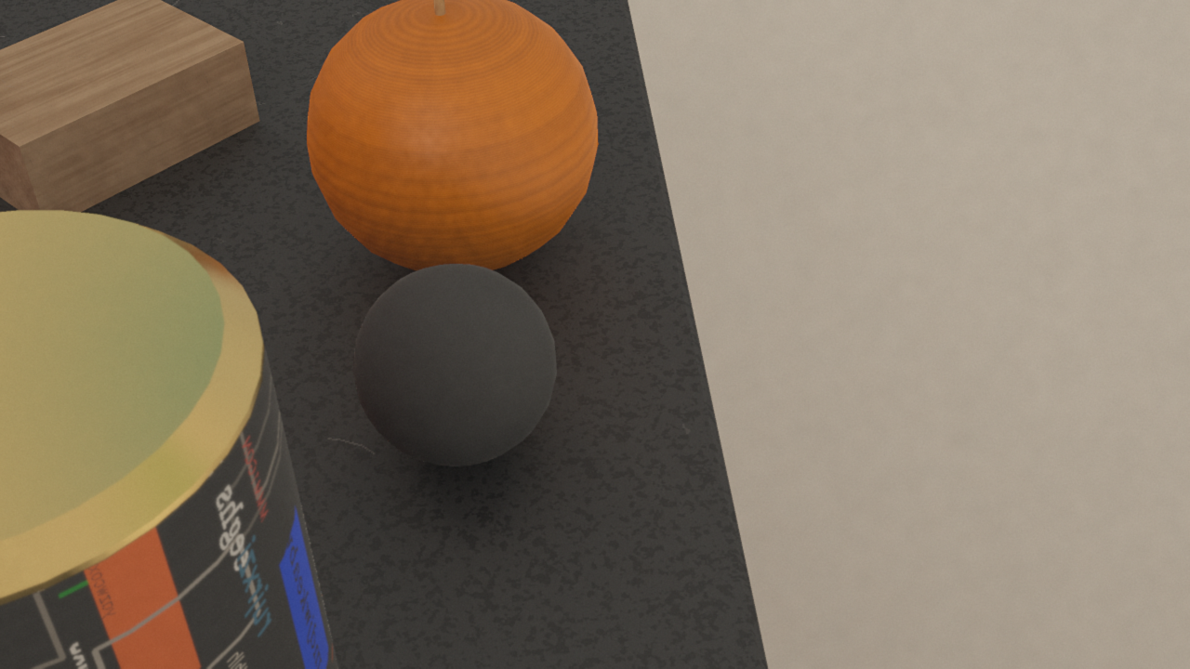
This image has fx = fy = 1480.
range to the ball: 0.29 m
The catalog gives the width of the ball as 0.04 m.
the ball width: 0.04 m
